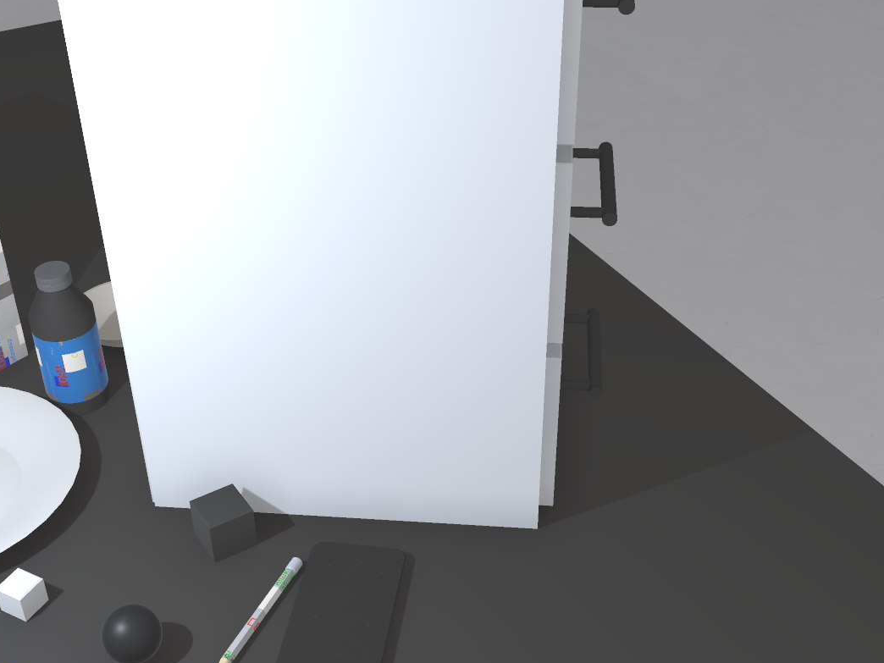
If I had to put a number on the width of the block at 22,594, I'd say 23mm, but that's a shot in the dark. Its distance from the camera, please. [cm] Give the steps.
True size ≈ 3.6 cm
Edges: (5, 610), (39, 576)
Size in the image = √((39 − 5)² + (610 − 576)²) = 48 px
Focal length ≈ 1250 px
Depth = focal length × true size ÷ size in the image = 1250 × 3.6 ÷ 48 = 93.8 cm
